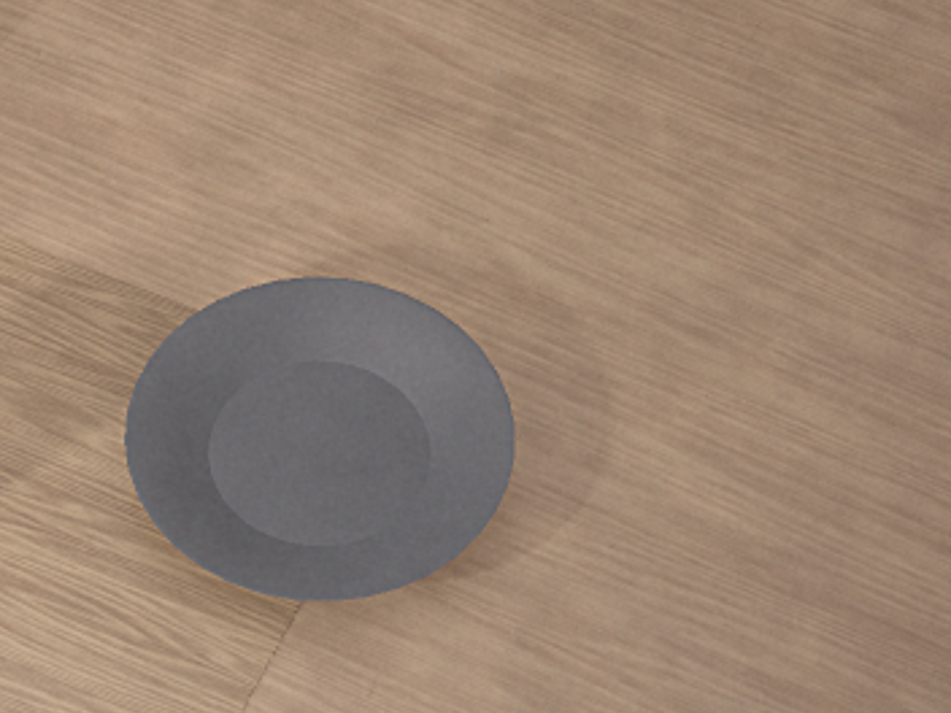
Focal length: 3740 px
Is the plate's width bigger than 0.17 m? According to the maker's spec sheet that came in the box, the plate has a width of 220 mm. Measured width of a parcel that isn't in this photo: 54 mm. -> yes
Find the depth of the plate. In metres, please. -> The depth is 2.14 m.
